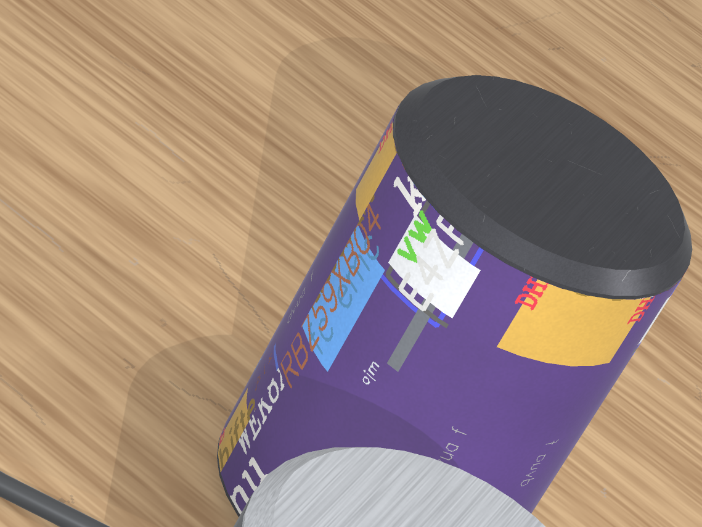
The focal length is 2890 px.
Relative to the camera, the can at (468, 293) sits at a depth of 62.2 centimetres.
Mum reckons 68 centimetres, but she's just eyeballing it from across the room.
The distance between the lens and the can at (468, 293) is 62.2 centimetres.
